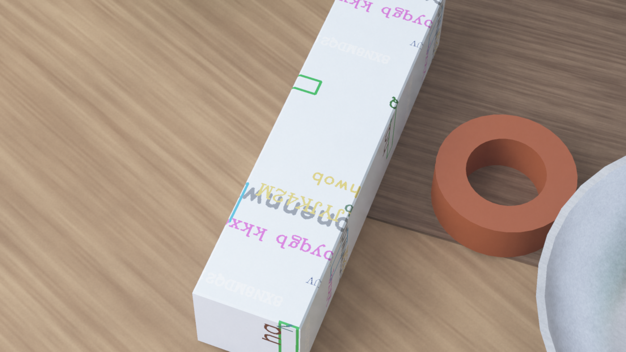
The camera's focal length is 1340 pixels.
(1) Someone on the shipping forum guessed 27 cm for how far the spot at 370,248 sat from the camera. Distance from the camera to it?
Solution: 53.1 cm.
